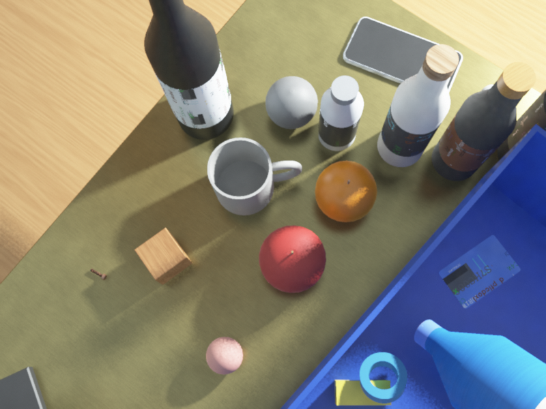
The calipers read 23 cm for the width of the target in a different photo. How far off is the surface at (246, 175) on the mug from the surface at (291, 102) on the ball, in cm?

11.2 cm

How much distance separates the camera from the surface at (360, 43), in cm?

81.9 cm

